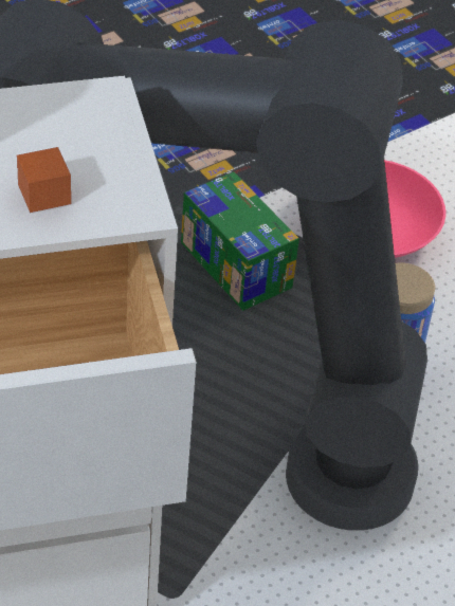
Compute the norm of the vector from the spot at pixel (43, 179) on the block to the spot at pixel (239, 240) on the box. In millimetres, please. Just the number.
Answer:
624
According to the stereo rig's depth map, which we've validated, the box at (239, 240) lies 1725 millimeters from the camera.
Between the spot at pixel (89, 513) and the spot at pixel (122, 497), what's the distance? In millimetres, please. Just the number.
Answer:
27
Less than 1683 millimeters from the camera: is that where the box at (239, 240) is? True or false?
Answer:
False.
